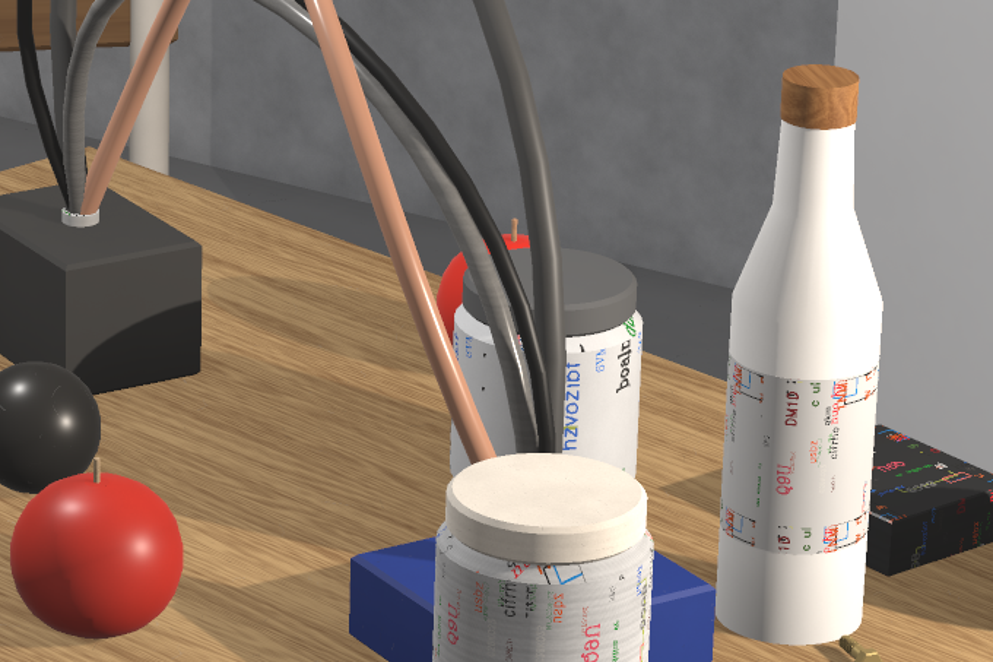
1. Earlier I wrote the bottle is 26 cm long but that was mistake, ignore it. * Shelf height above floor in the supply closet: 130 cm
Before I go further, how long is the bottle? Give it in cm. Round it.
Roughly 24 cm at its longest.
